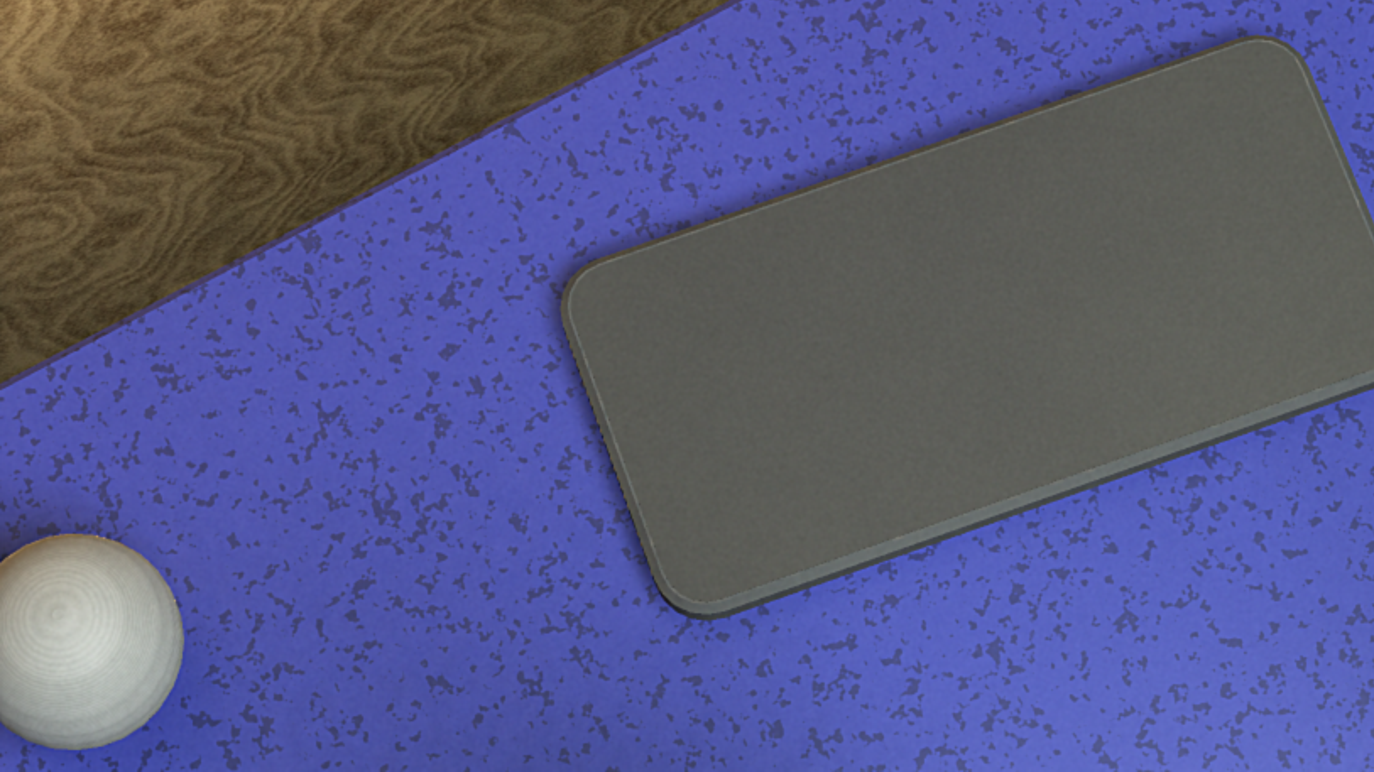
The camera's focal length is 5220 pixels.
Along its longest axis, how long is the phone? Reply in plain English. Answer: Along its longest axis, the phone measures 153 millimeters.
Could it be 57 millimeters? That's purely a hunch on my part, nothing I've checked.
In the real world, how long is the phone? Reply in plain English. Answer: The true length of the phone, not its pixel size, is 153 millimeters.
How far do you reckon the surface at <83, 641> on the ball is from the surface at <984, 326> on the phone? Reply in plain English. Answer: From the surface at <83, 641> on the ball to the surface at <984, 326> on the phone it is 180 millimeters.
